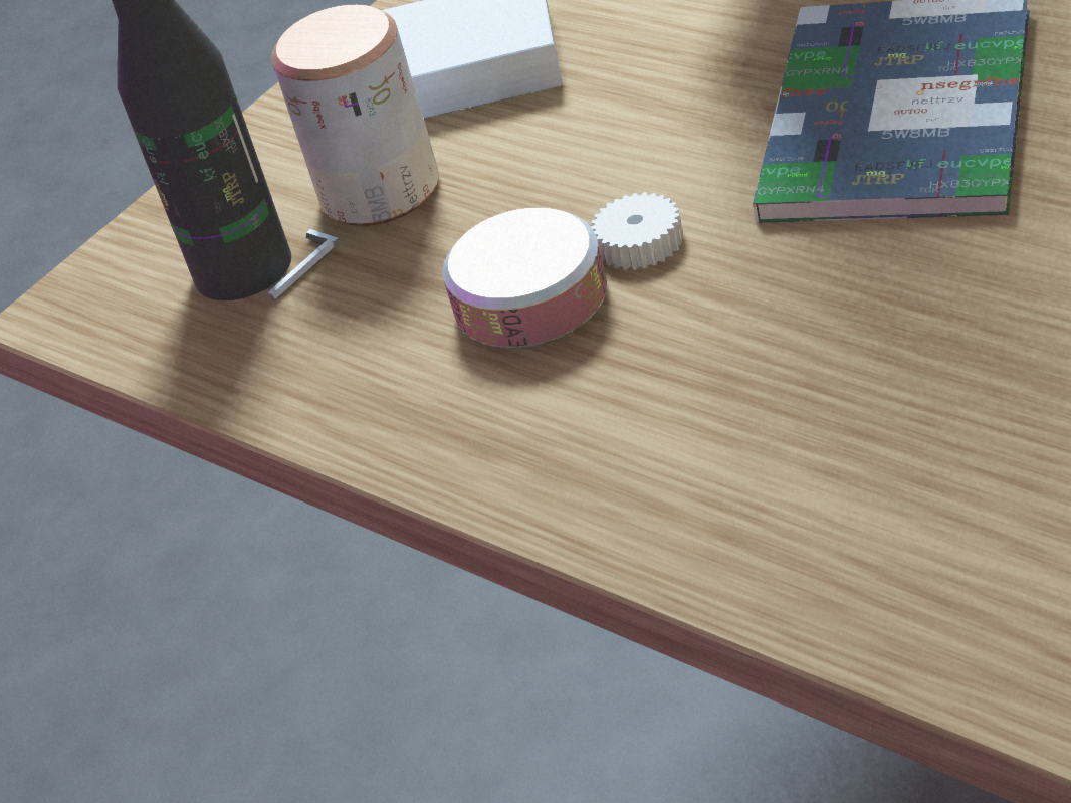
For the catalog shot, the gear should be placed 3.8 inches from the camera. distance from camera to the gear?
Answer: 45.2 inches
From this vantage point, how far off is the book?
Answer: 46.3 inches
